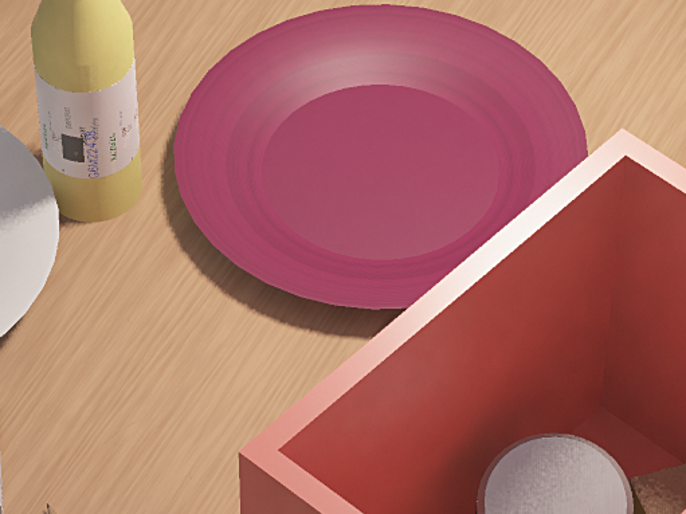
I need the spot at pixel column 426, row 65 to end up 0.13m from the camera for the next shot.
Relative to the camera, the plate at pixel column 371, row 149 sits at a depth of 2.12m.
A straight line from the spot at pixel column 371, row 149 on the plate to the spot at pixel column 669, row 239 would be 0.33m long.
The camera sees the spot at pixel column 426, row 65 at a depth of 2.16m.
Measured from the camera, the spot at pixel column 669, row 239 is 1.84m away.
